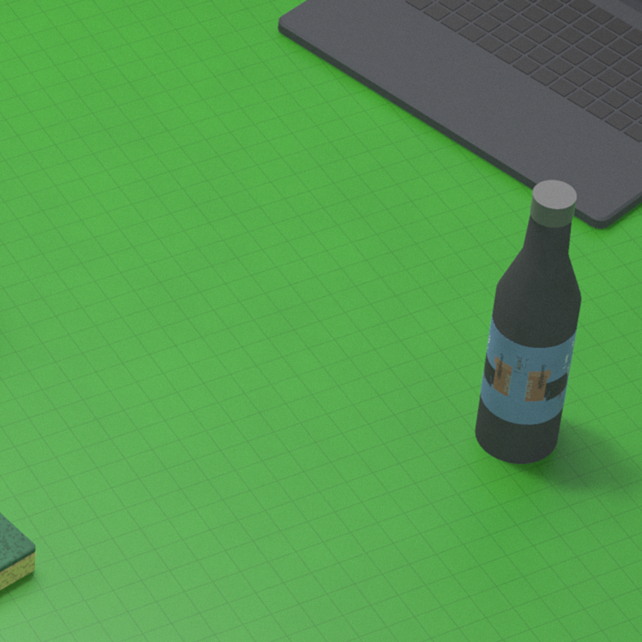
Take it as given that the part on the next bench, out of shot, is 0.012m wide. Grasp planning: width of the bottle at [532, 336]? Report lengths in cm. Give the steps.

Distance ≈ 251.8 cm
Edges: (491, 315), (576, 328)
Span in the image = √((576 - 491)² + (328 - 315)²) = 86 px
Focal length ≈ 3610 px
Physical span = distance × span in the image / focal length = 251.8 × 86 / 3610 = 6.0 cm
